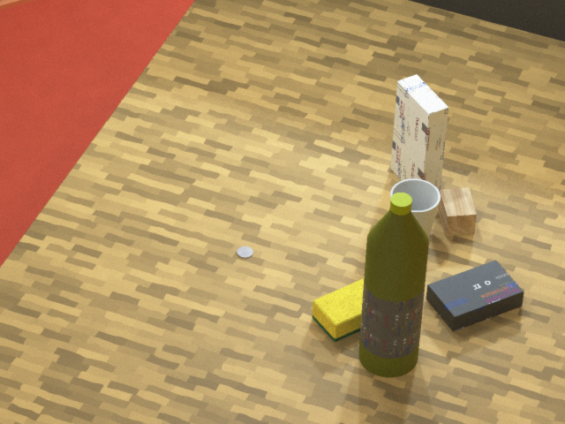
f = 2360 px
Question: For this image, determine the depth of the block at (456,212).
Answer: 3.68 m

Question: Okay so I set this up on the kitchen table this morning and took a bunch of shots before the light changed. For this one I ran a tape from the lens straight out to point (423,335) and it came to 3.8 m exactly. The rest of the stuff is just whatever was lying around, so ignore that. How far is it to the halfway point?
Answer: 1.9 m

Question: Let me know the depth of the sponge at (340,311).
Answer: 3.78 m

